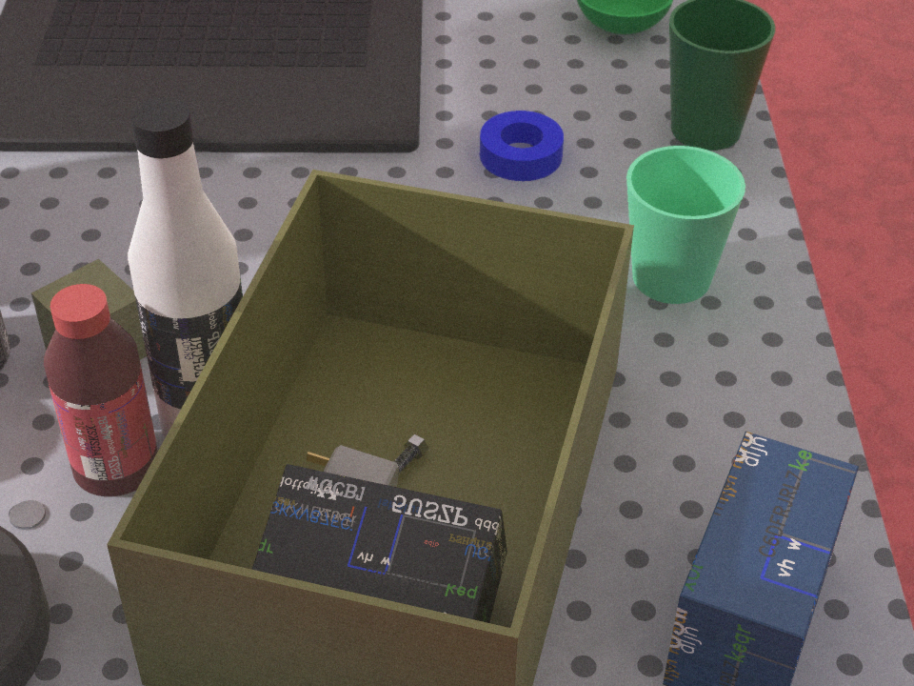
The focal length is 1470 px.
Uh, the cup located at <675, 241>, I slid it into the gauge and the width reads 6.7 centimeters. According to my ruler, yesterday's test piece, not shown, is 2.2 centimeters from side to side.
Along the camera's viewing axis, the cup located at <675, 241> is 94.6 centimeters out.
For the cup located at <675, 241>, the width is 6.7 centimeters.
